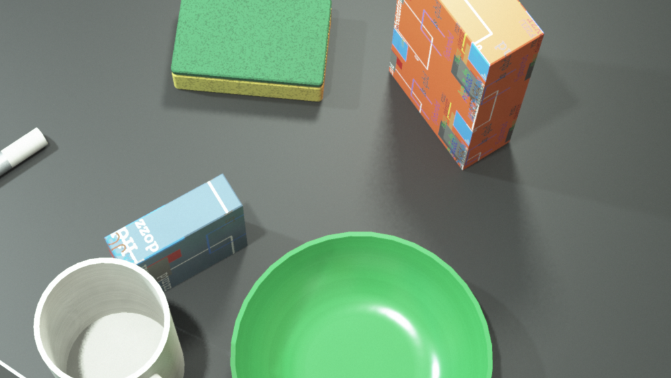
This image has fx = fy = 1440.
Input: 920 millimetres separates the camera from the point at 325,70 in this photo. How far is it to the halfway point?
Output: 460 millimetres.
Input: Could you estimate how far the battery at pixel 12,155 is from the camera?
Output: 897 millimetres.
